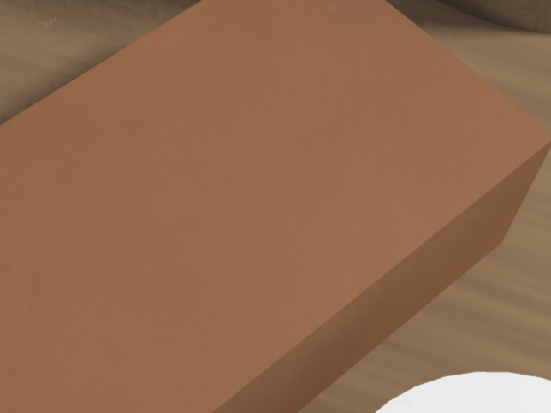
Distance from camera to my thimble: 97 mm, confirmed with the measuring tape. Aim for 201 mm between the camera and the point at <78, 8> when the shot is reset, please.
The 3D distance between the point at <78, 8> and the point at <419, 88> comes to 76 mm.
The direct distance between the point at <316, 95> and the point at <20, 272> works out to 59 mm.
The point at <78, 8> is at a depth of 276 mm.
